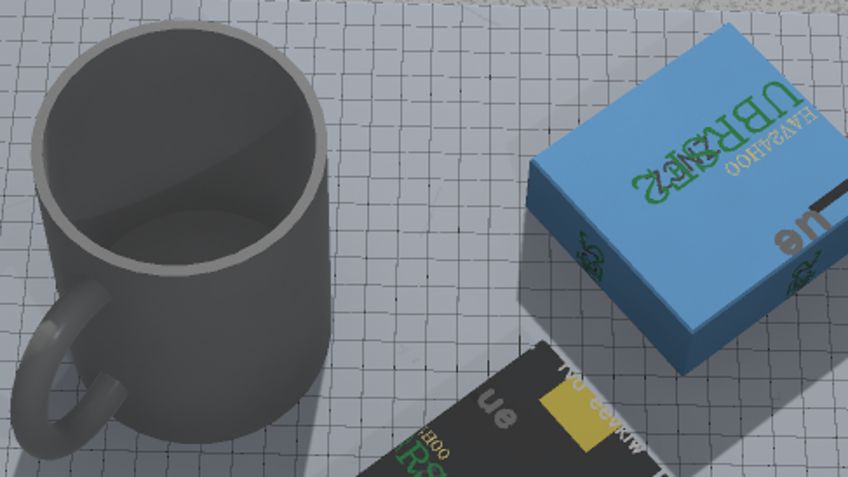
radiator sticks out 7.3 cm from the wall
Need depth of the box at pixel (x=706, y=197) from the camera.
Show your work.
Real size: about 8.3 cm
Edge pixels: (593, 278), (817, 110)
Size in the image = sqrt((817 - 593)^2 + (278 - 110)^2) = 280 px
Focal length: about 2740 px
Distance = focal length * real size / size in the image = 2740 * 8.3 / 280 = 81.2 cm
